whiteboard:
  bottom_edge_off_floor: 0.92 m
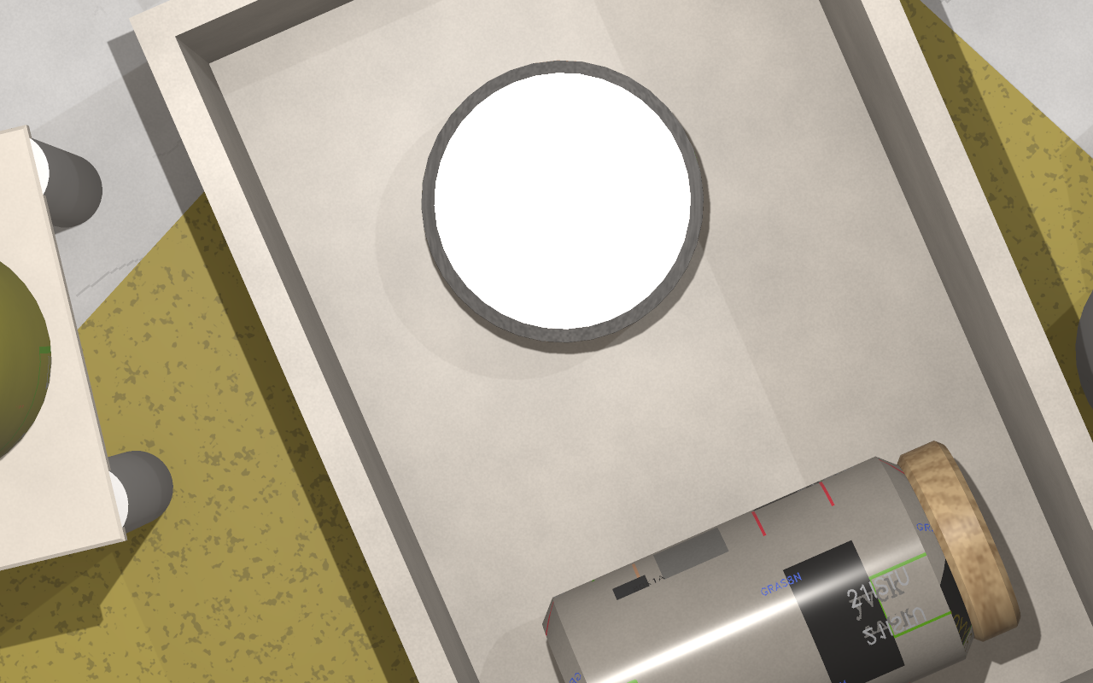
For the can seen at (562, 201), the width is 0.08 m.
